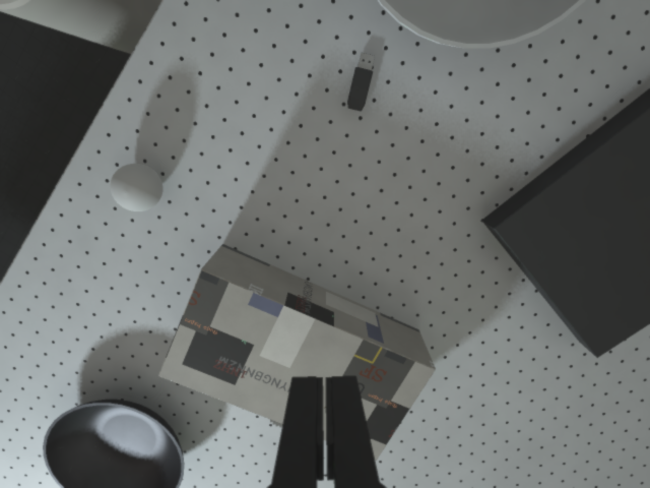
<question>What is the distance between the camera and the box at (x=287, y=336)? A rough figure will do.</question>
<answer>34 cm</answer>
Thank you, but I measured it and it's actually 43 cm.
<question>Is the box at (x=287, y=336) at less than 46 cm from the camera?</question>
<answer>yes</answer>
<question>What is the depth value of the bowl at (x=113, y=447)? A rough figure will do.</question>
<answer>58 cm</answer>
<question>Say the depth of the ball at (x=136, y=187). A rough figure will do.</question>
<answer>42 cm</answer>
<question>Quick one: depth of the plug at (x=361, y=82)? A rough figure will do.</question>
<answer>43 cm</answer>
